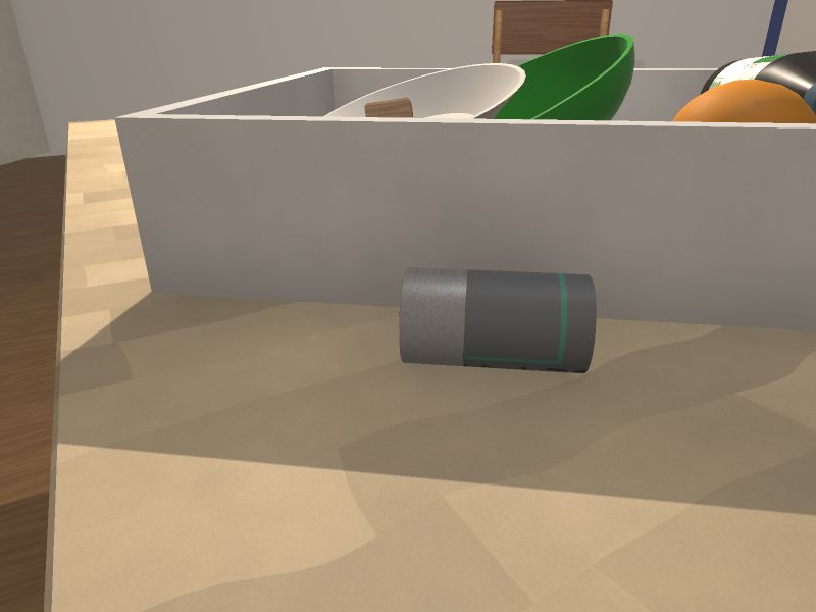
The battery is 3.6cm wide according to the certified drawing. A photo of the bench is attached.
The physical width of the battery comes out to 3.6cm.
